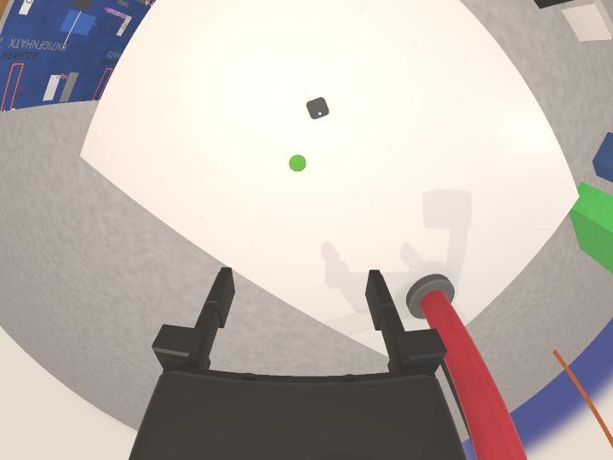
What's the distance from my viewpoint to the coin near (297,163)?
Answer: The coin near (297,163) sits about 34.3 centimetres away.
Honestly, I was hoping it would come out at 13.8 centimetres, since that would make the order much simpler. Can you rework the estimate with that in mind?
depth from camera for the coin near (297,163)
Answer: I'd say 34.3 centimetres.
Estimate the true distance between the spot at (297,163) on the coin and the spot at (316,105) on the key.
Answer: That's roughly 8 centimetres.
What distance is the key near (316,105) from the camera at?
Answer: That's 31 centimetres.
